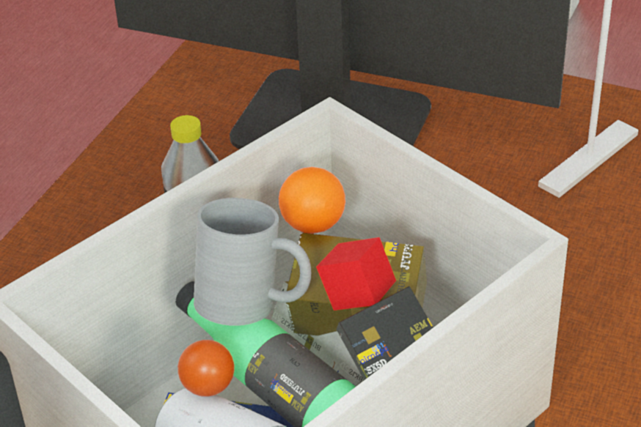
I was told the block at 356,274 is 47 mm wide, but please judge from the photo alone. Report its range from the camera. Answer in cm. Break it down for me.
True size ≈ 6.1 cm
Endpoints: (324, 286), (388, 261)
Size in the image = sqrt((388 - 324)^2 + (286 - 261)^2) = 69 px
Focal length ≈ 1330 px
Depth = focal length * true size / size in the image = 1330 * 6.1 / 69 = 117.6 cm
